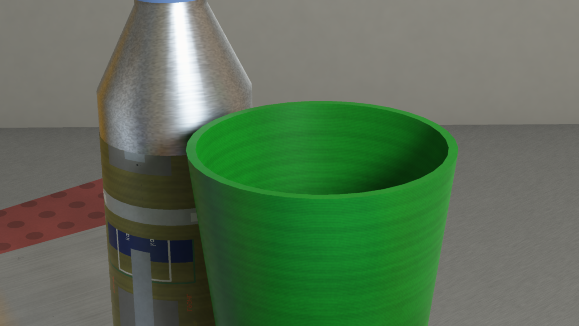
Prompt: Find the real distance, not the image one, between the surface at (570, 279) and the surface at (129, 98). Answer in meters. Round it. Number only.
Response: 1.73

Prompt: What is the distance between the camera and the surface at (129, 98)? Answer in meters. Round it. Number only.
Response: 0.41

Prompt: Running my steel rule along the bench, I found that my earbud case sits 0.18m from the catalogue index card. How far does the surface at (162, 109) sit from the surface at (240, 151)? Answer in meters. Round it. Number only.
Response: 0.03

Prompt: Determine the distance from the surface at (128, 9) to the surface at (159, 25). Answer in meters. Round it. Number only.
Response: 2.29

